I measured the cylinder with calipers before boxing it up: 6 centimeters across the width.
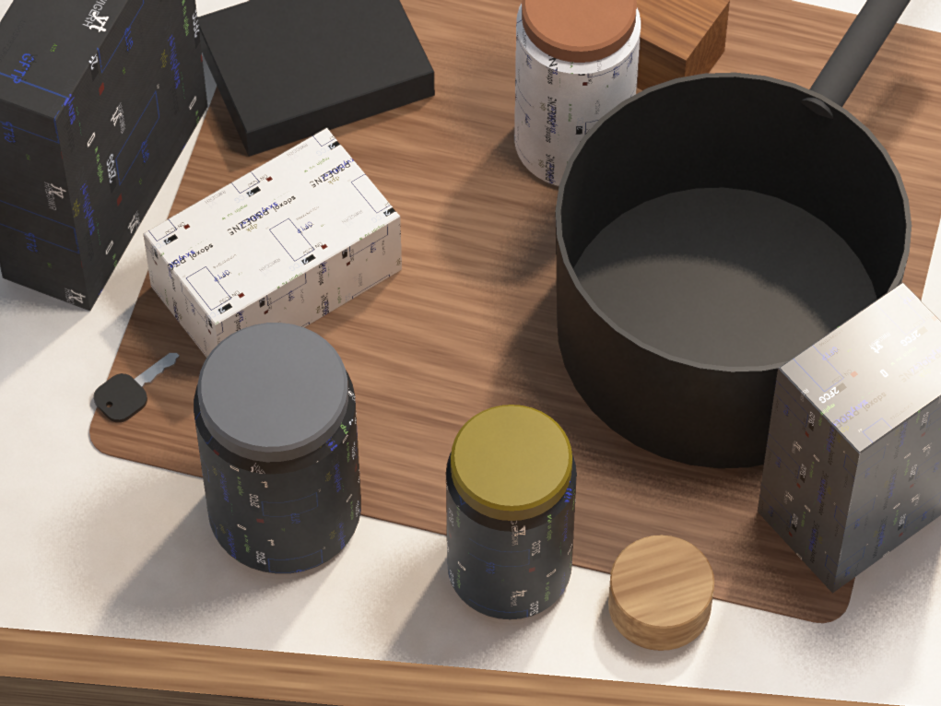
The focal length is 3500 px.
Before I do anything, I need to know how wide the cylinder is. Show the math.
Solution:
Actual span = 6.0 cm, as given
No estimate is needed, so the answer is 6.0 cm.
